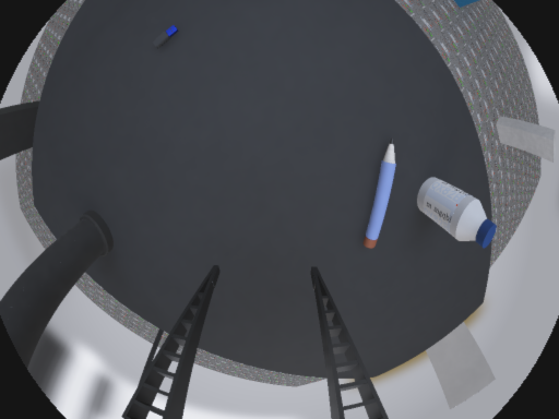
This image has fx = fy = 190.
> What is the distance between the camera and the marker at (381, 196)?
~0.197 metres
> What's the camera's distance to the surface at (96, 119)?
~0.152 metres
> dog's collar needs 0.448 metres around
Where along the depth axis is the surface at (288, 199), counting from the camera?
~0.213 metres
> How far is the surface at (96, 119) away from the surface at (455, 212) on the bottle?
~0.484 metres
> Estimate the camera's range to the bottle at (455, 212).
~0.143 metres
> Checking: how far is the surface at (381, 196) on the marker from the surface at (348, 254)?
~0.099 metres
